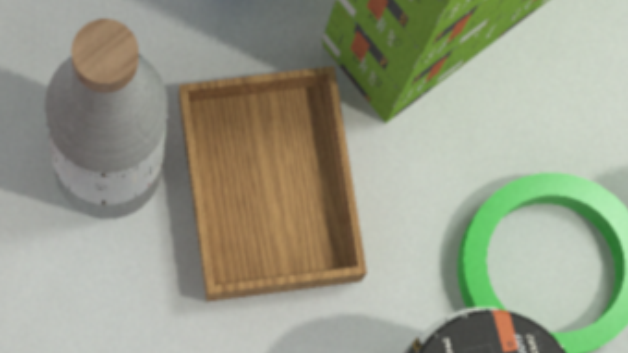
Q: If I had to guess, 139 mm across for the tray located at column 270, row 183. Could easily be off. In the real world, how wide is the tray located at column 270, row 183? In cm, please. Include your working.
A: Distance ≈ 110.4 cm
Opposite edges: (193, 193), (350, 172)
Span in the image = √((350 - 193)² + (193 - 172)²) = 158 px
Focal length ≈ 2030 px
Real span = distance × span in the image / focal length = 110.4 × 158 / 2030 = 8.6 cm
